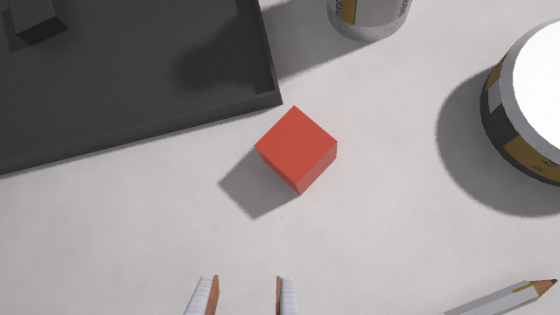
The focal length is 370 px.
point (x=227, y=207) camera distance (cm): 21.4
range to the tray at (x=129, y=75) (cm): 24.5
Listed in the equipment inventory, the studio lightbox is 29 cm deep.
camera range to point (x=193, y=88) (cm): 23.6
